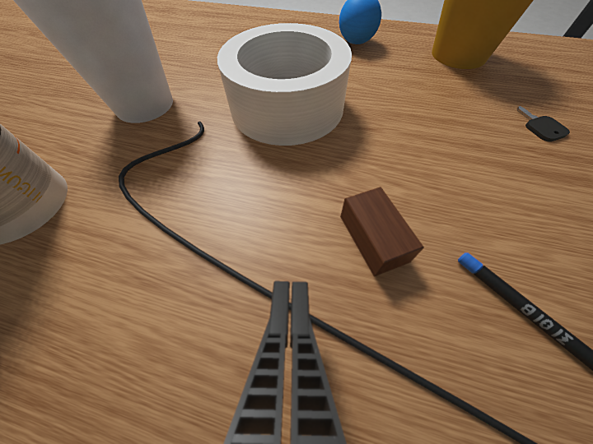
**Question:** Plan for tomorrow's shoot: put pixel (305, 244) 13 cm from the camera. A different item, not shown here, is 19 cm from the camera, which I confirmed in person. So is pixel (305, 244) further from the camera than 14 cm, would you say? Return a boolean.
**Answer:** true

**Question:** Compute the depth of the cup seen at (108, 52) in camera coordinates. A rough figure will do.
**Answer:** approx. 18 cm

